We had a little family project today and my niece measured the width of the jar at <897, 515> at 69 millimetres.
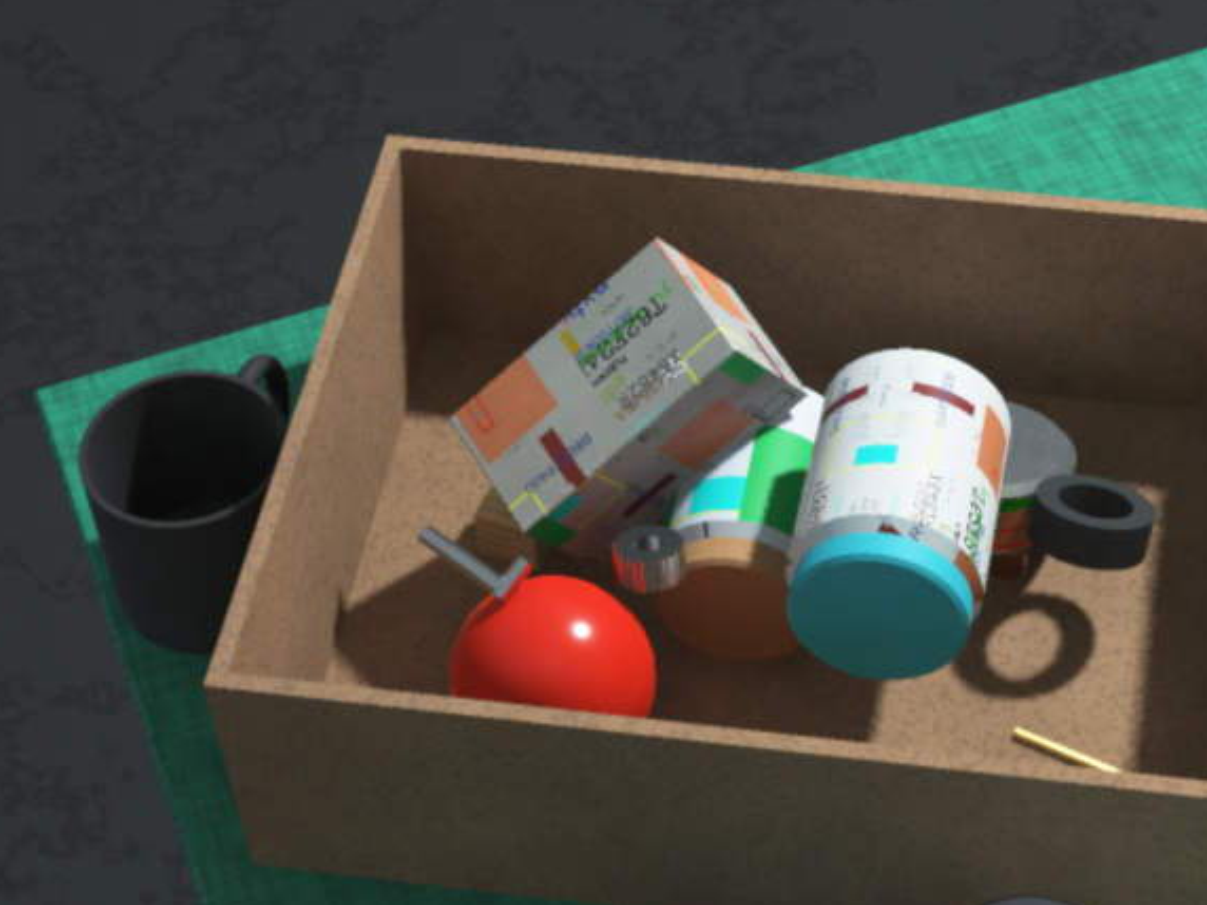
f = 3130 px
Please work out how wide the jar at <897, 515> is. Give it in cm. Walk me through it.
Actual span = 6.9 cm (given)
So the width is 6.9 cm.
